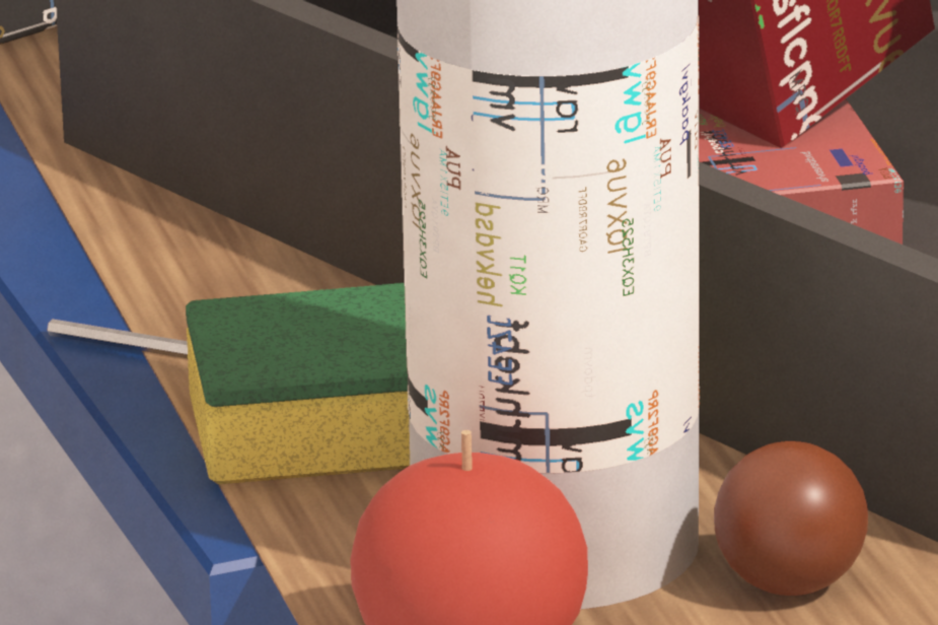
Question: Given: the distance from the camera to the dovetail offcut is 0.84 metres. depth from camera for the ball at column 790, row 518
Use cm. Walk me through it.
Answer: Real span ≈ 3.9 cm
Opposite edges: (714, 518), (867, 518)
Span in the image = 867 - 714 = 153 px
Focal length ≈ 5430 px
Distance from the camera = focal length × real span / span in the image = 5430 × 3.9 / 153 = 138.4 cm
